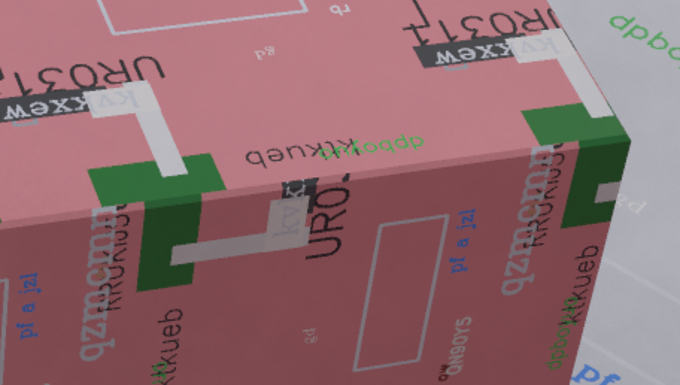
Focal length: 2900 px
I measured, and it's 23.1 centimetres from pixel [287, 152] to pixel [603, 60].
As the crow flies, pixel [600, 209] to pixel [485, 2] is 2.9 centimetres.
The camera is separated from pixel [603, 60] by 54.2 centimetres.
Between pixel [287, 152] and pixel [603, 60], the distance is 23.1 centimetres.
